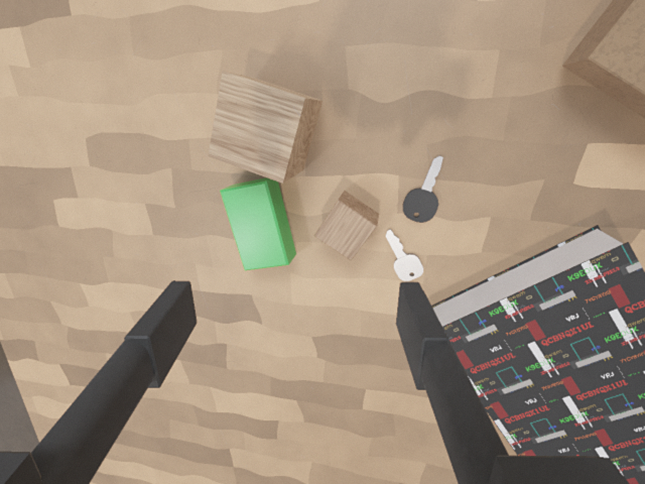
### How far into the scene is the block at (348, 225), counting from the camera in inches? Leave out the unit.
9.3

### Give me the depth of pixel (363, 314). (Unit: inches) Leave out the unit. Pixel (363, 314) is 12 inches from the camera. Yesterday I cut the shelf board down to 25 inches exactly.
12

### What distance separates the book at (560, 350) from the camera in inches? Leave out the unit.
9.6

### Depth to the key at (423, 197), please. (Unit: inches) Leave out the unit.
10.1

